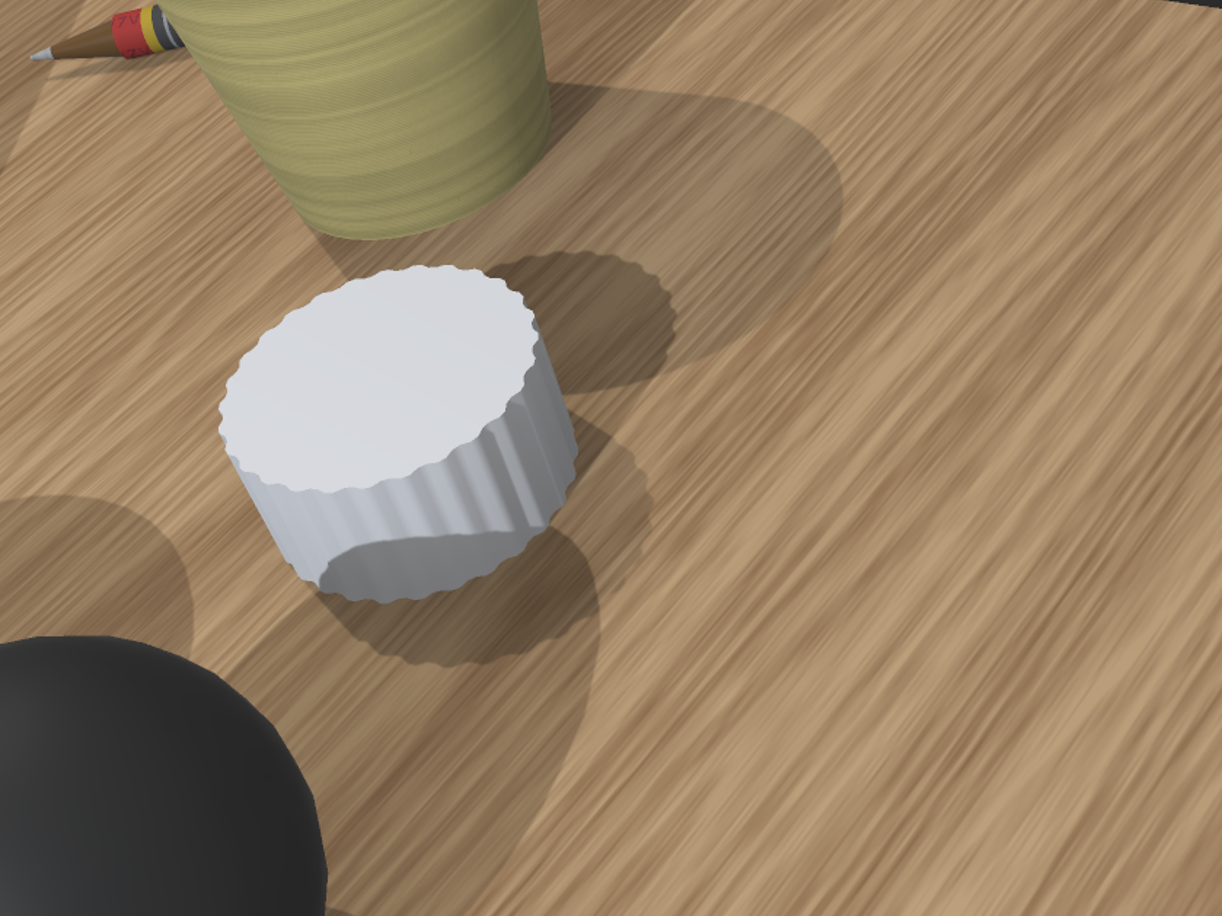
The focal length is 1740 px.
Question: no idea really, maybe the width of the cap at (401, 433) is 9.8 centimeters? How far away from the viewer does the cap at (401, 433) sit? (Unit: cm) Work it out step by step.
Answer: Real size ~ 4.7 cm
Endpoints: (256, 504), (550, 364)
Size in pixels = sqrt((550 - 256)**2 + (504 - 364)**2) = 326 px
Depth = focal length * real size / size in pixels = 1740 * 4.7 / 326 = 25.1 cm
